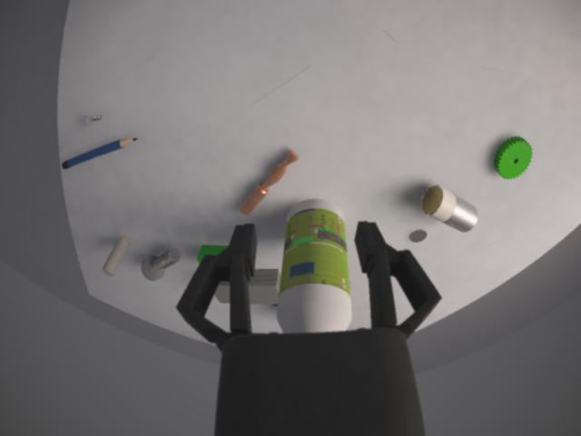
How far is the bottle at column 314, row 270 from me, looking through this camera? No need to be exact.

About 8in.

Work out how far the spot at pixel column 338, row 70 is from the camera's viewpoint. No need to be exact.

It's about 7in away.

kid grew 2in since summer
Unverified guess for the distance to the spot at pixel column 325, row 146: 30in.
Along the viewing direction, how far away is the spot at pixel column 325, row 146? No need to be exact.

Somewhere near 9in.

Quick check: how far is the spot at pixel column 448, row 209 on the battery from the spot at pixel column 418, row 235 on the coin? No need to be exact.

Around 3in, point to point.

